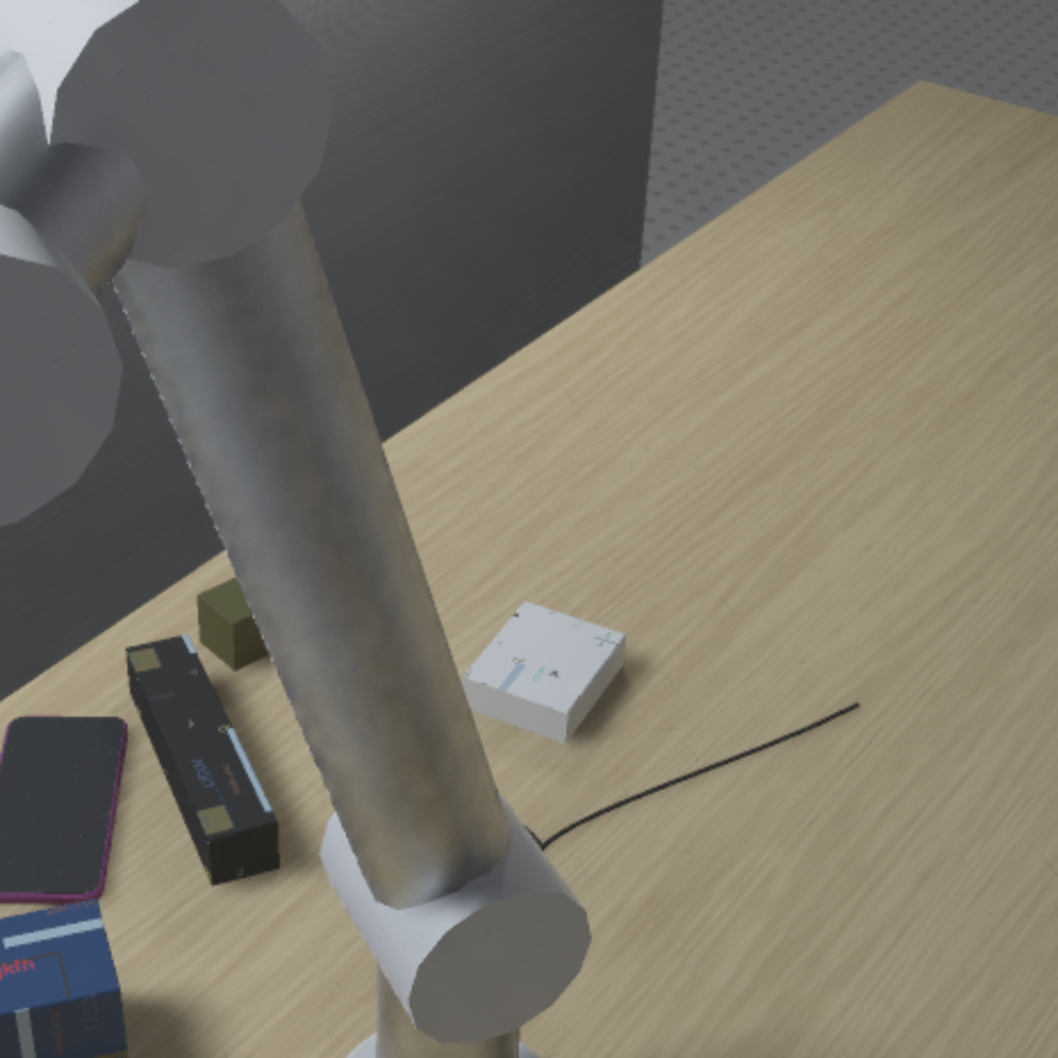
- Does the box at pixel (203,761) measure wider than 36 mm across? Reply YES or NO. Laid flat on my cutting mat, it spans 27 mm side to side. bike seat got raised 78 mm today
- NO
